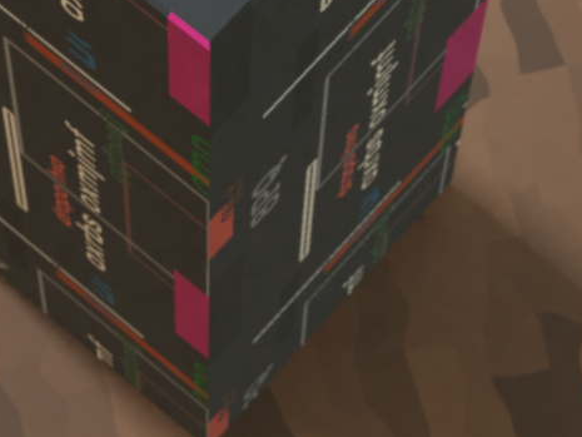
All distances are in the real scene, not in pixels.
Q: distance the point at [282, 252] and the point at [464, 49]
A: 2 in.
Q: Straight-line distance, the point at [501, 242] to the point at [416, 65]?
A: 3.7 in.
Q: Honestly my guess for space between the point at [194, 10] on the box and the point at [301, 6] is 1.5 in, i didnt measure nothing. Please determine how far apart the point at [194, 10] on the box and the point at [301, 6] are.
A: 1 in.
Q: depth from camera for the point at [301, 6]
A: 17.1 in.
